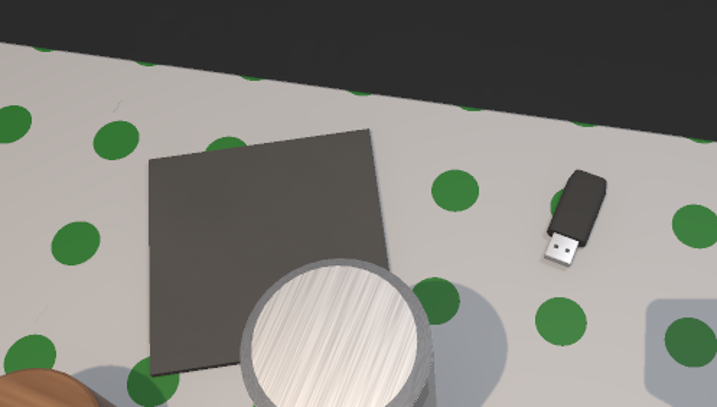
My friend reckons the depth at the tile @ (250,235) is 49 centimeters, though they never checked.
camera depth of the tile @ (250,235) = 39.5 centimeters
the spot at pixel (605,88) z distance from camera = 153 centimeters
